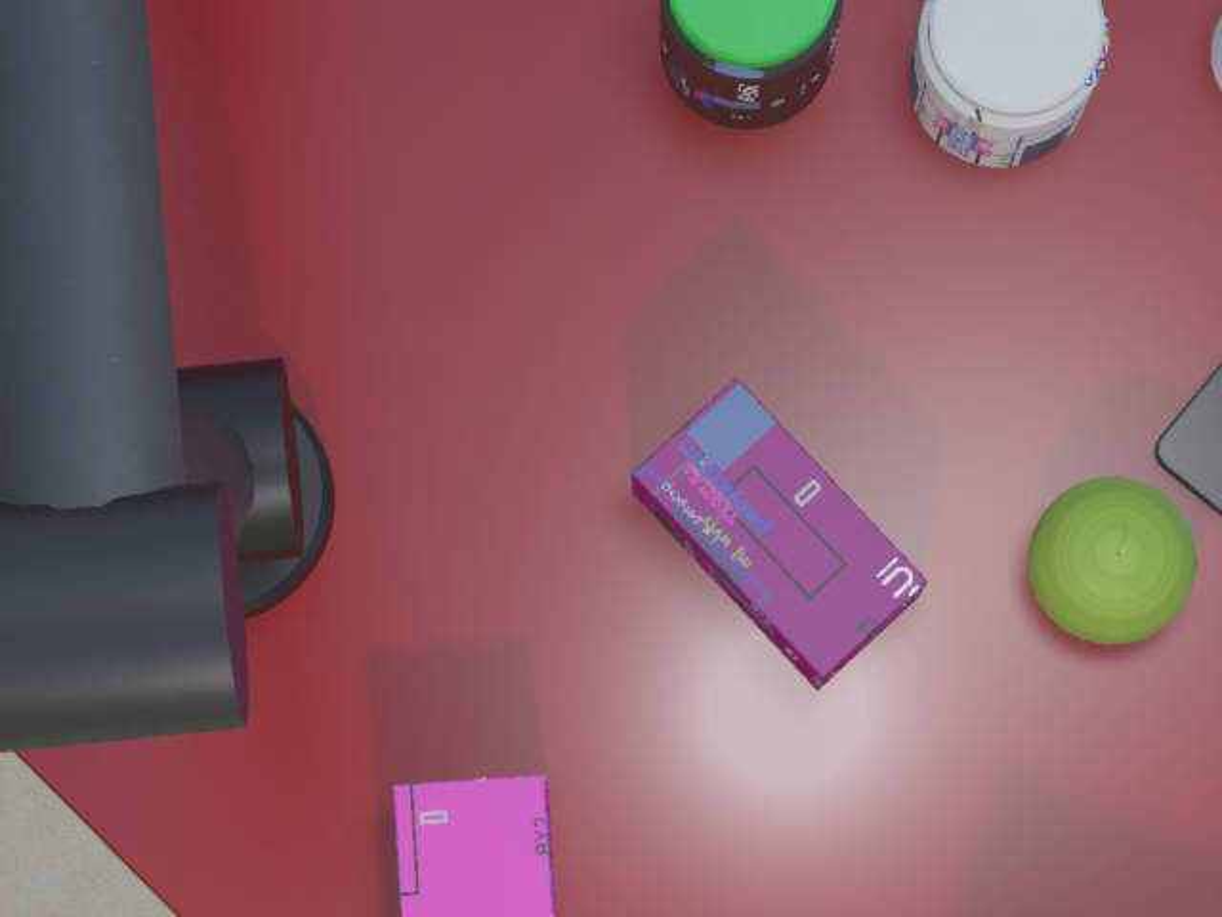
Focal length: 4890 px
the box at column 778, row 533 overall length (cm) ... 13
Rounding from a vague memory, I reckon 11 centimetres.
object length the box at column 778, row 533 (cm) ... 13
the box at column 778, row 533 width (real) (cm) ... 7
